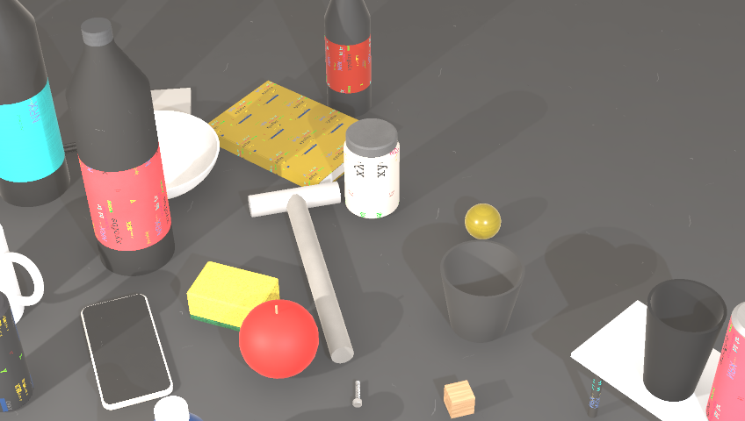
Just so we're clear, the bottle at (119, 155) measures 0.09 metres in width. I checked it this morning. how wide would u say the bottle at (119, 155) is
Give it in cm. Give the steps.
Actual size = 9.0 cm (as stated)
There's nothing to calculate: the width is 9.0 cm.
